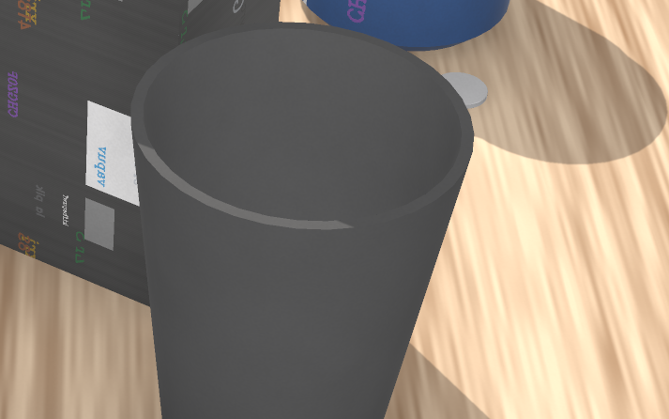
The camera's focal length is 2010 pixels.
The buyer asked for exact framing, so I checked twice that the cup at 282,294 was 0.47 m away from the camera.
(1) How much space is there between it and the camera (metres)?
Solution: 0.47
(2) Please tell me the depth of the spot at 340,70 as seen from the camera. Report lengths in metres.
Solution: 0.52
